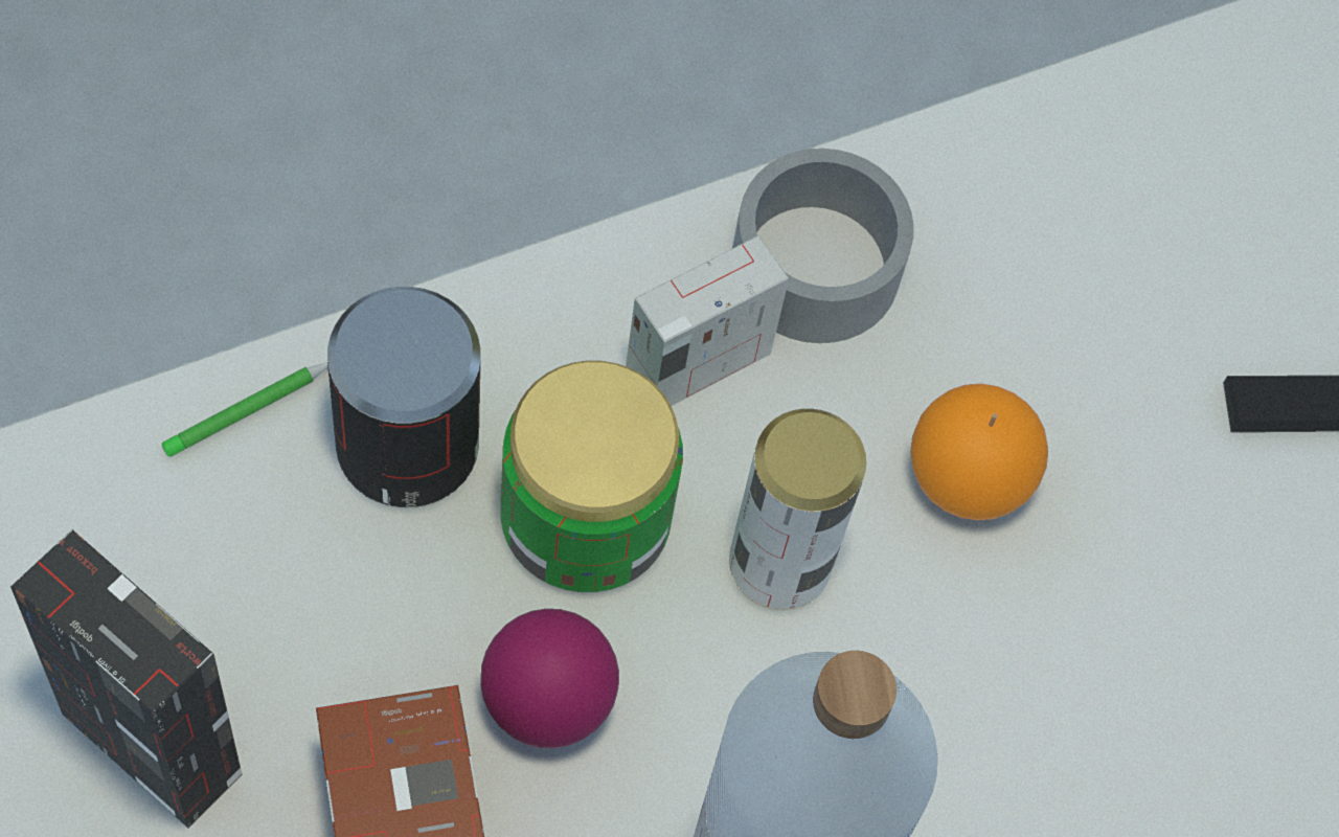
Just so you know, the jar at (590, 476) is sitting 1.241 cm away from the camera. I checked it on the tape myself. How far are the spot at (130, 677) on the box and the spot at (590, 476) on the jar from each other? About 0.248 meters.
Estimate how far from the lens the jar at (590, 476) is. I think there's been a mix-up: it looks like 1.241 meters, not 1.241 cm.
